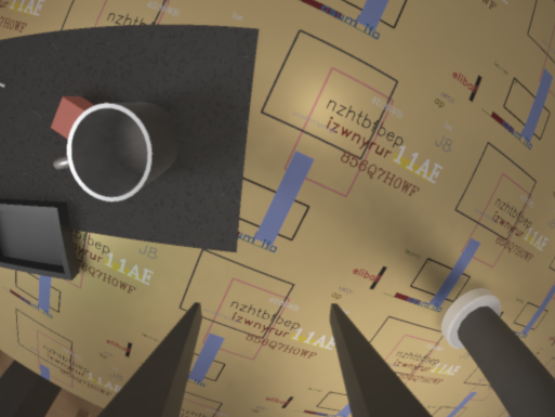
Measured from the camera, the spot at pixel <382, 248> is 33.2 centimeters away.
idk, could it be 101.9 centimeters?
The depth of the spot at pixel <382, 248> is 33.2 centimeters.
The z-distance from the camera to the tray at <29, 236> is 31.2 centimeters.
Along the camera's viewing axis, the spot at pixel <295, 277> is 33.9 centimeters out.
